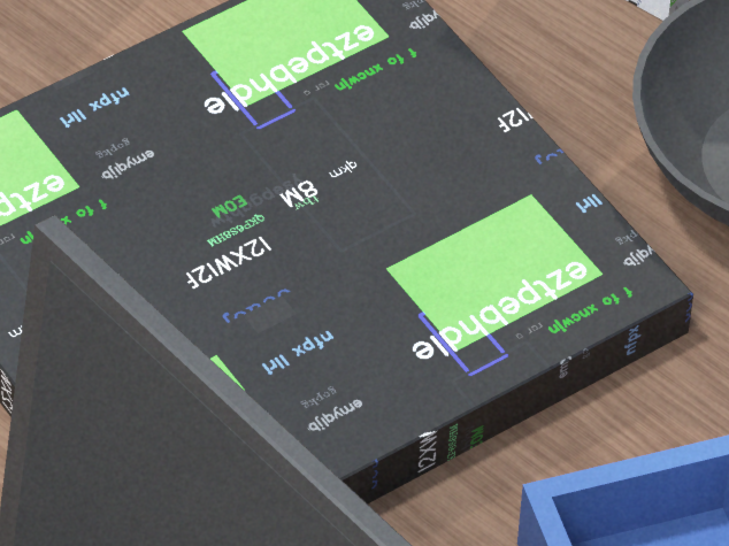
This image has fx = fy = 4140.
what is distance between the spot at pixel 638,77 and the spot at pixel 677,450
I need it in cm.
Roughly 17 centimeters
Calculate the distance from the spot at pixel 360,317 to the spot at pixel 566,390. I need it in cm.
Roughly 8 centimeters
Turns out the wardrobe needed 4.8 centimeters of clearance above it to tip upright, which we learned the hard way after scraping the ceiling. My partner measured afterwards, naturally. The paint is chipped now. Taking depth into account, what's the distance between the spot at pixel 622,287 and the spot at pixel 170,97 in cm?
Roughly 19 centimeters
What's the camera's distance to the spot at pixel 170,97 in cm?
Roughly 158 centimeters
